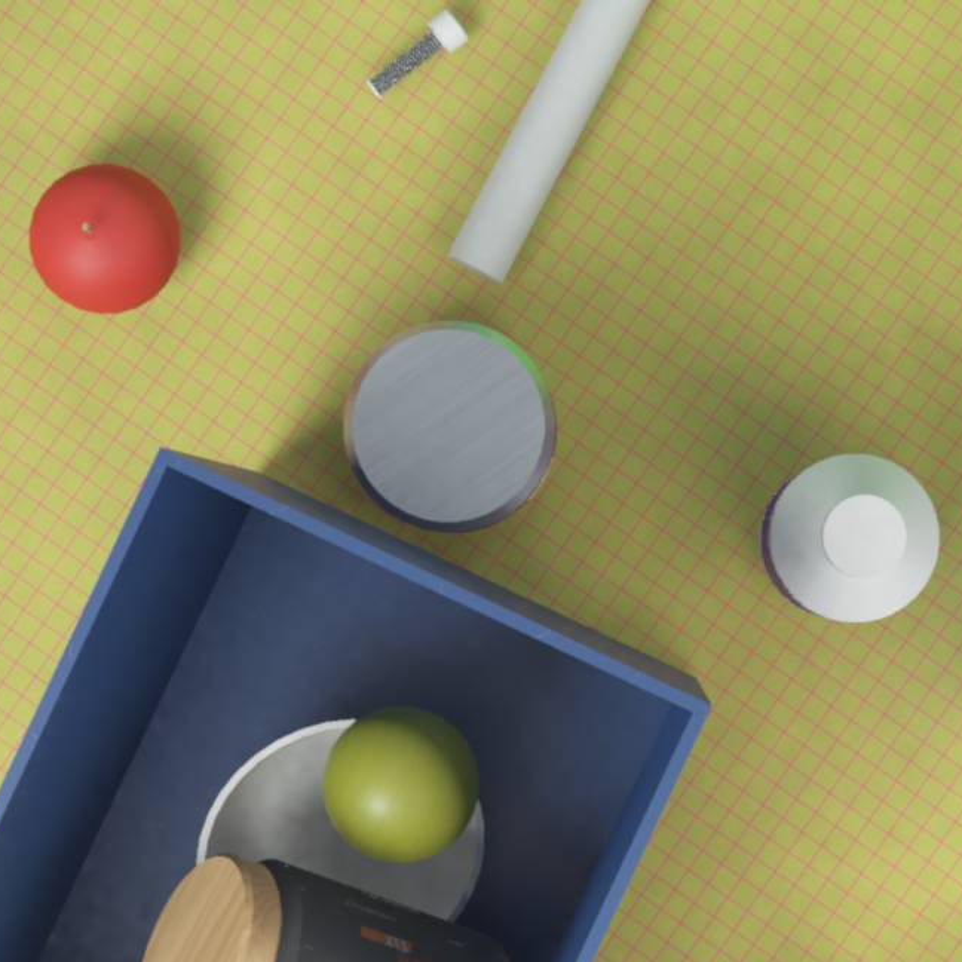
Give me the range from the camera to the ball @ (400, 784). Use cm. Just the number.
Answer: 95.4
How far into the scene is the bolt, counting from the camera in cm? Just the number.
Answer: 107.2
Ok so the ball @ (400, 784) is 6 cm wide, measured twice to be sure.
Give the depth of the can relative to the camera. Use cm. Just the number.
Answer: 109.5
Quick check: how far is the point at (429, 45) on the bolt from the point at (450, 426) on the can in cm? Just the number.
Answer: 16.7
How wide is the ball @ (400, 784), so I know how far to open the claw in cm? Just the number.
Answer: 6
